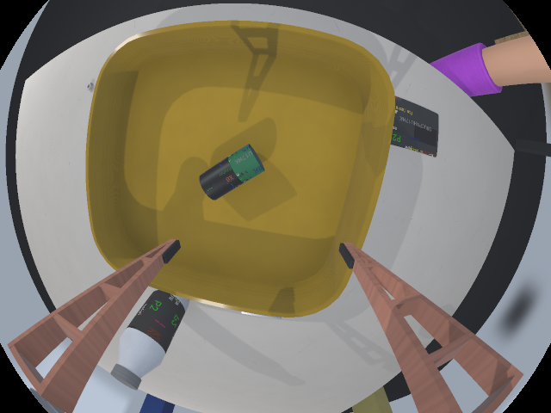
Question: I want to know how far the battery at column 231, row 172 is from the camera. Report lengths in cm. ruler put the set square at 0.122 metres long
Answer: around 14.2 centimetres

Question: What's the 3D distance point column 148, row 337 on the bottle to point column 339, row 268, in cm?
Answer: around 20 centimetres

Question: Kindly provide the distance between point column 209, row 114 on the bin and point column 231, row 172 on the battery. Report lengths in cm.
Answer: around 6.4 centimetres

